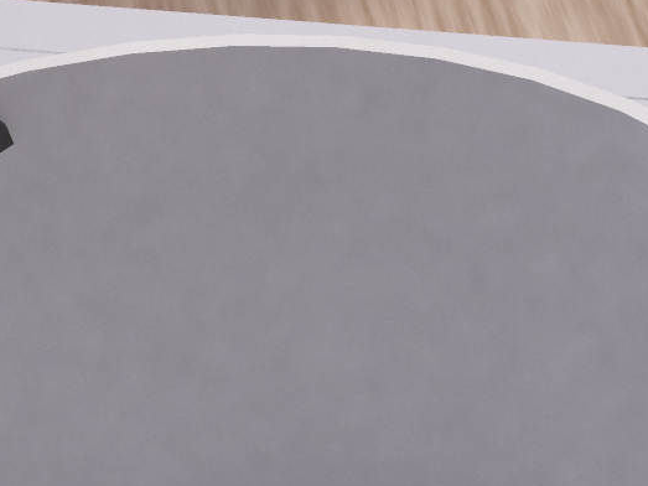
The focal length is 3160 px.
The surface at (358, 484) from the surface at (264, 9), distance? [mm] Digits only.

818

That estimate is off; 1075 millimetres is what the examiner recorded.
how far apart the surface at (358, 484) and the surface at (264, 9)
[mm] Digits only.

1075

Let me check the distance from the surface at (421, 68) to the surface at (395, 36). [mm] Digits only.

241

